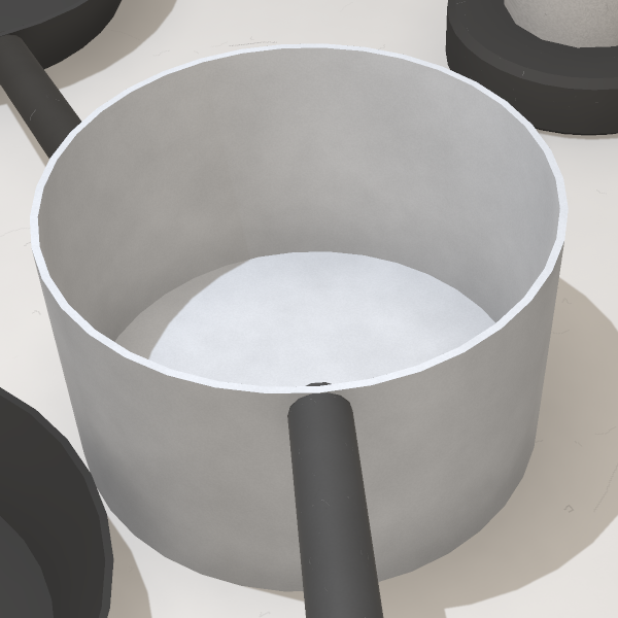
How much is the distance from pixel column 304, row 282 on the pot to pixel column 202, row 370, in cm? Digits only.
7
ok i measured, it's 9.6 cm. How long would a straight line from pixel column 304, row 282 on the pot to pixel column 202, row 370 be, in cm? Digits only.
9.6
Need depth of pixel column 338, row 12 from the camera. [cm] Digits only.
120.4
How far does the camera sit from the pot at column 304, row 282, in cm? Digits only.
97.9
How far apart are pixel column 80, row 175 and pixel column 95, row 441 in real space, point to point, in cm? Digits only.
15
